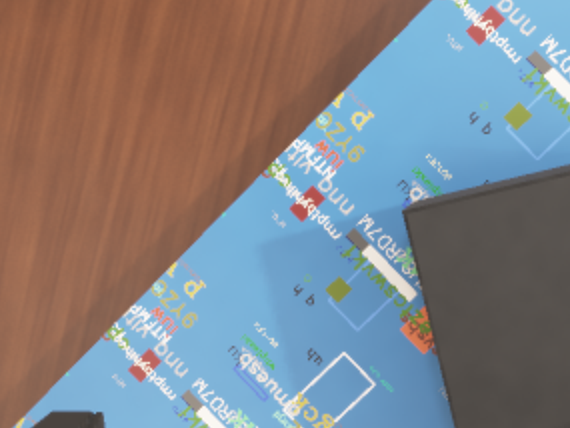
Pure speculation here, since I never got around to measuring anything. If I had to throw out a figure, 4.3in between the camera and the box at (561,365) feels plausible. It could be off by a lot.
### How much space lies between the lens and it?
~5.5in

